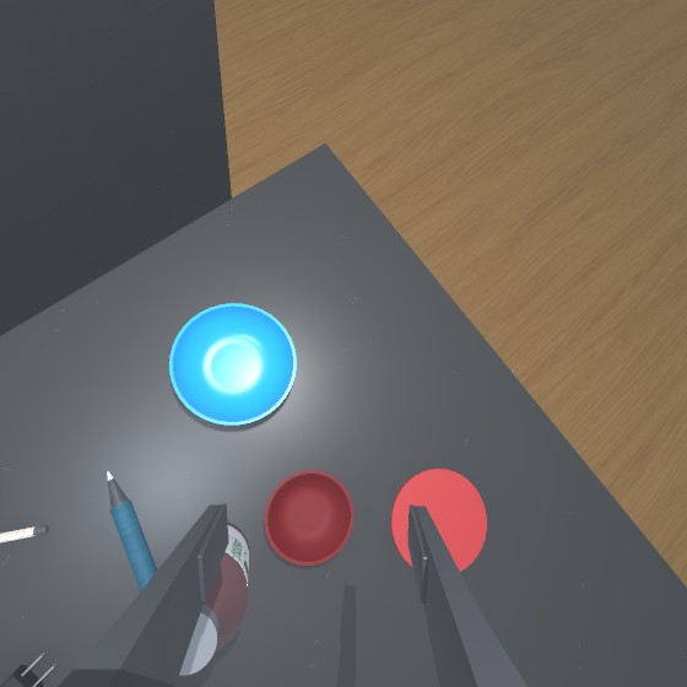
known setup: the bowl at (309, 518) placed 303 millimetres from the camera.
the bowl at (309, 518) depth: 303 millimetres
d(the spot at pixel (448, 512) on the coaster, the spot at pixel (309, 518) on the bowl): 104 millimetres
